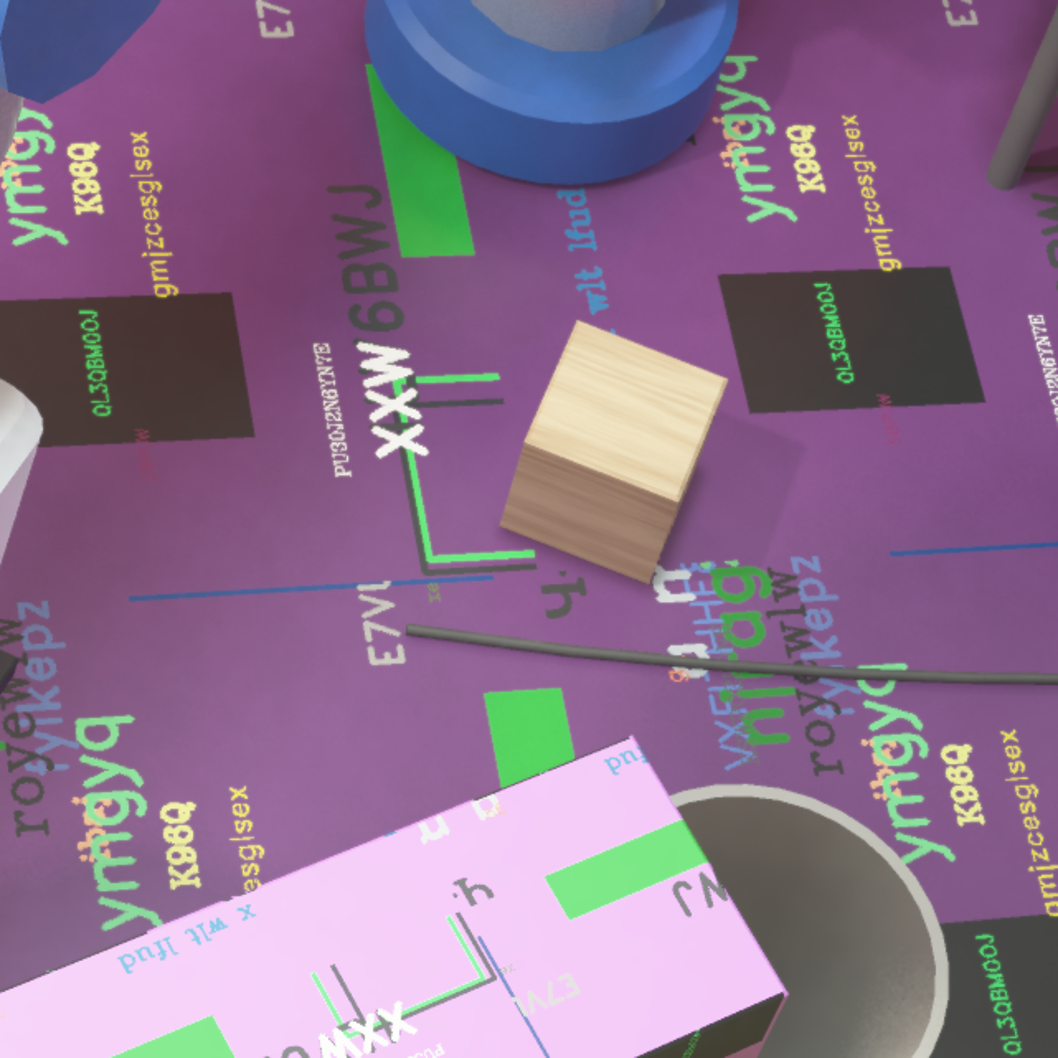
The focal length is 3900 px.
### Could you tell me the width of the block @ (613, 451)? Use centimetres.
4.2 centimetres

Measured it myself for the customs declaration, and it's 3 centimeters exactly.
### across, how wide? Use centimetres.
3 centimetres

